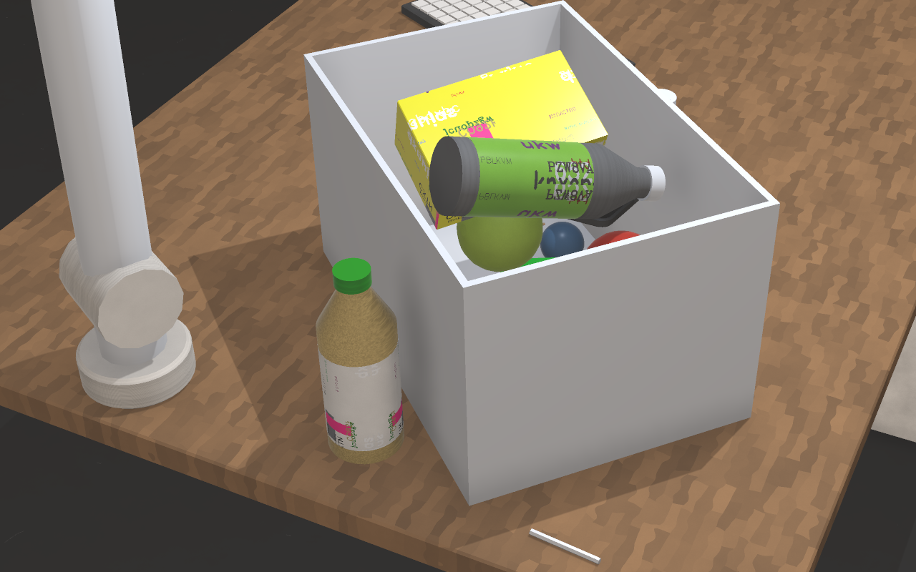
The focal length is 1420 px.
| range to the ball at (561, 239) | 1357 mm |
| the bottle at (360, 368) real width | 63 mm |
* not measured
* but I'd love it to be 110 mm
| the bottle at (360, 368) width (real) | 63 mm |
